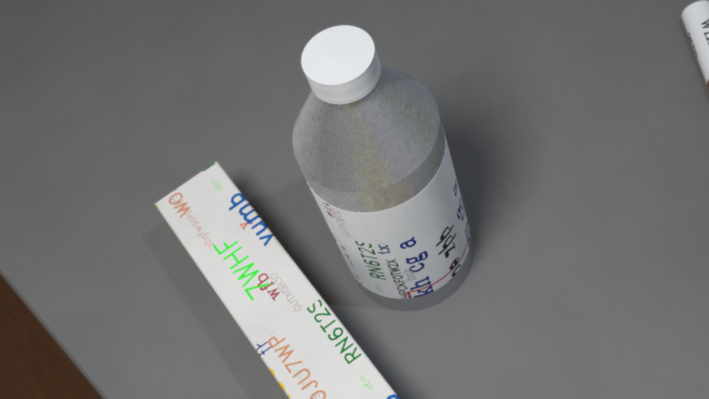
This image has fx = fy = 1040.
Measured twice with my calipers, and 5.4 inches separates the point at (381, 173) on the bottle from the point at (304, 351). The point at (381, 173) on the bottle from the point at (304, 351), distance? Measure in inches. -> 5.4 inches
